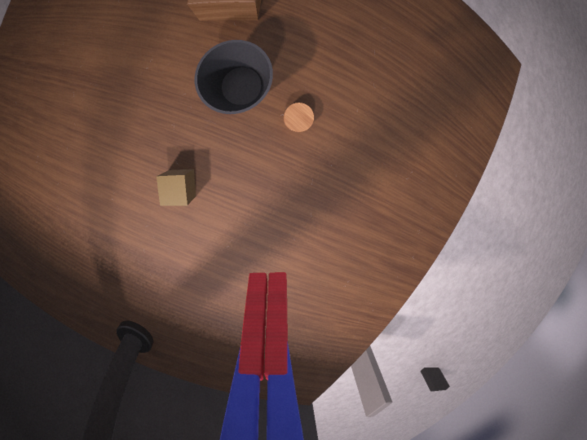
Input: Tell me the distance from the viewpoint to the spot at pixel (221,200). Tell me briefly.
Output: Maybe 35.2 cm.
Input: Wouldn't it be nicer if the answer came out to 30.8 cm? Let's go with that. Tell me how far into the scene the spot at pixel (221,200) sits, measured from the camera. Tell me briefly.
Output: 35.2 cm from the camera.
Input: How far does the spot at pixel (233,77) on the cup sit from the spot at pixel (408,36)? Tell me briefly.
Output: Somewhere around 26.6 cm.
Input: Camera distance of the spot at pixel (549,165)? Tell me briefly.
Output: Depth: 125.3 cm.
